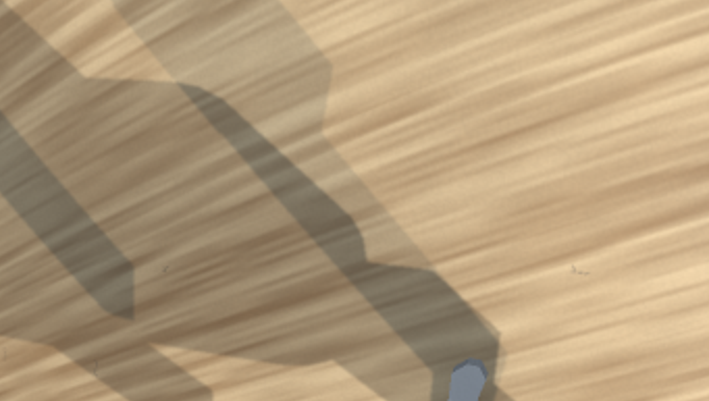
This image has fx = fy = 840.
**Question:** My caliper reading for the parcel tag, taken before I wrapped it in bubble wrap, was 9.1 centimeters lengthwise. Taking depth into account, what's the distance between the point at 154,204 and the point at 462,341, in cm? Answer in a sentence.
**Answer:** I get 7.3 centimeters.

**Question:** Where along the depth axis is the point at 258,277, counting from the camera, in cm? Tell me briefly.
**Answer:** 18 centimeters or so.

